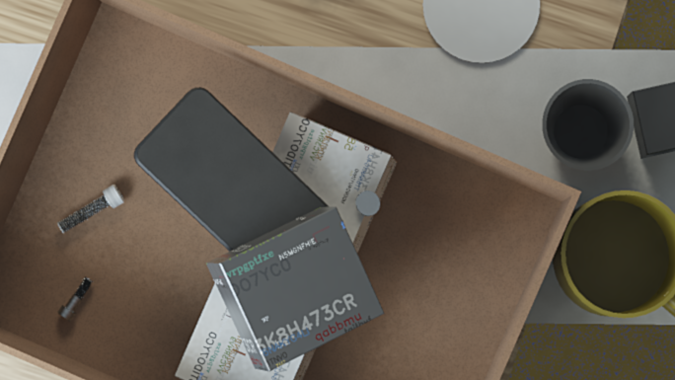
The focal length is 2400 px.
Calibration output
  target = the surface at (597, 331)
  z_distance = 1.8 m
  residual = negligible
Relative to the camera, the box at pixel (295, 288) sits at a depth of 1.21 m.
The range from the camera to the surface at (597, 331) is 1.8 m.
